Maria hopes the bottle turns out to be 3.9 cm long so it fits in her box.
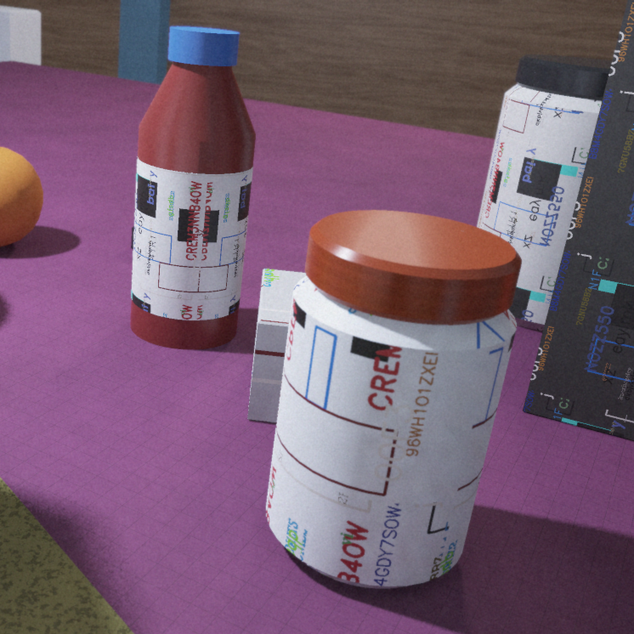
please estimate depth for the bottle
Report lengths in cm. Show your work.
True span: about 14.0 cm
Edge pixels: (186, 348), (202, 28)
Apparent span = sqrt((202 - 186)^2 + (348 - 28)^2) = 320 px
Focal length: about 830 px
Depth = focal length * true span / apparent span = 830 * 14.0 / 320 = 36.3 cm
